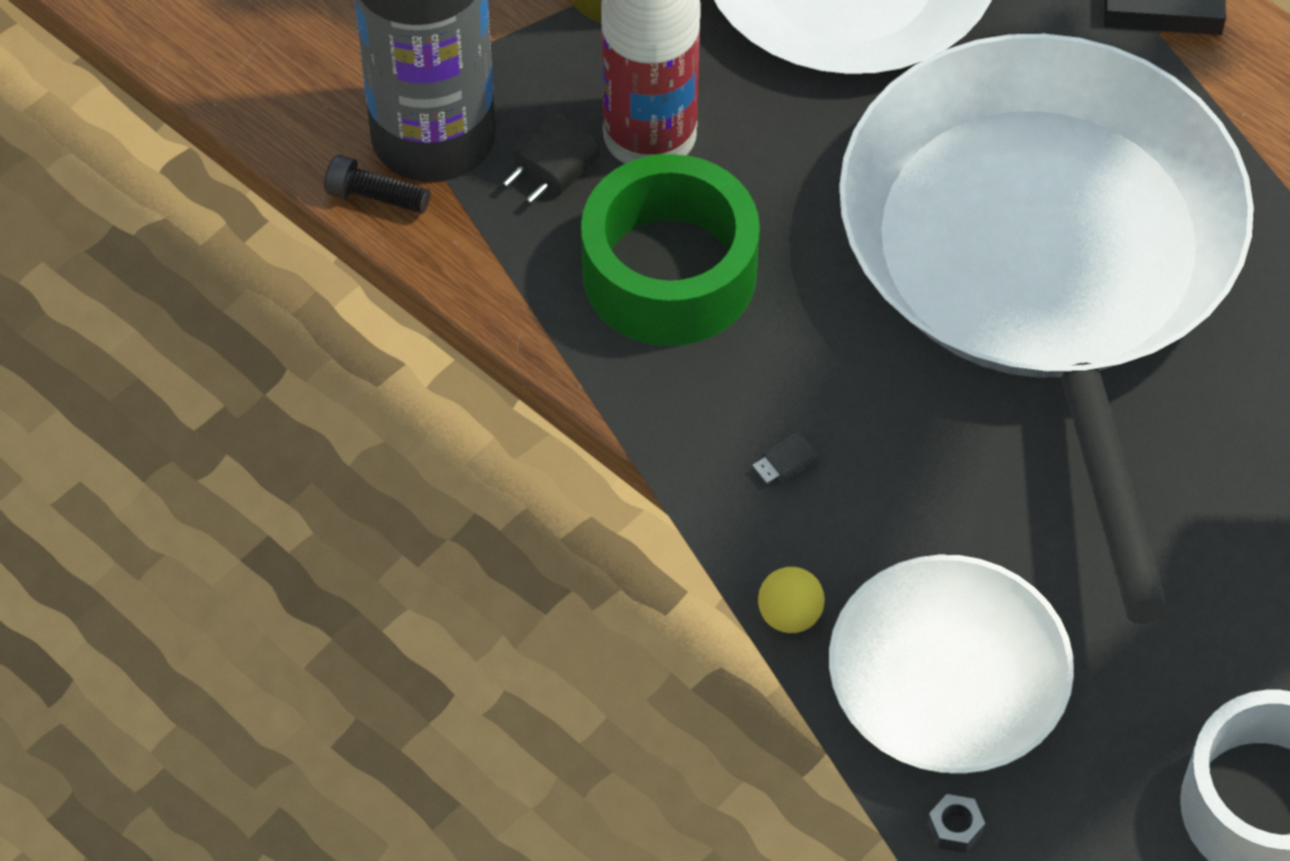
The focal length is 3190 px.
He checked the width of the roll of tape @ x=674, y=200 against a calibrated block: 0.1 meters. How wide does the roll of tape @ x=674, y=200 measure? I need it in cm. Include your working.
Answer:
Real size = 10.0 cm (given)
There's nothing to calculate: the width is 10.0 cm.
